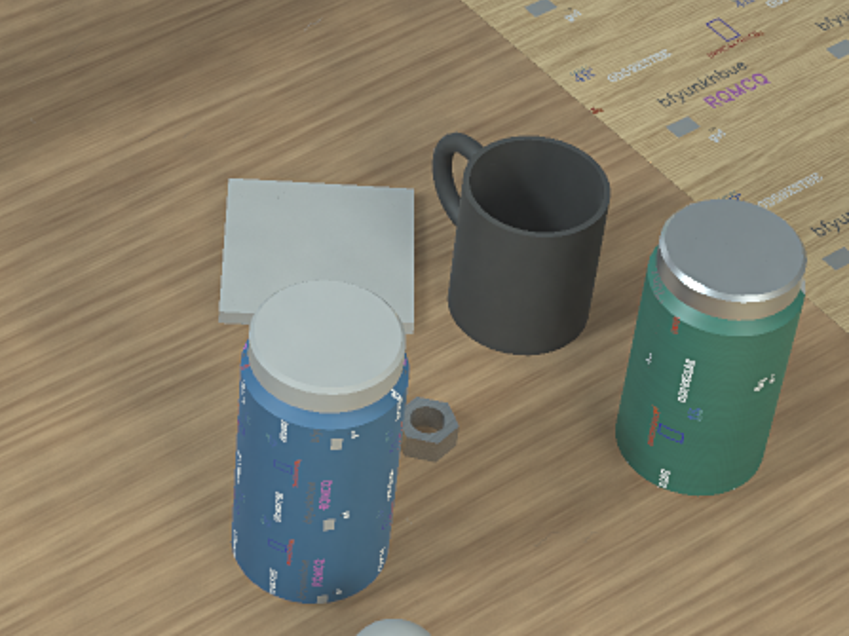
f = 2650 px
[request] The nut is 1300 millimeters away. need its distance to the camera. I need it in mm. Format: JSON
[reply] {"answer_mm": 1300}
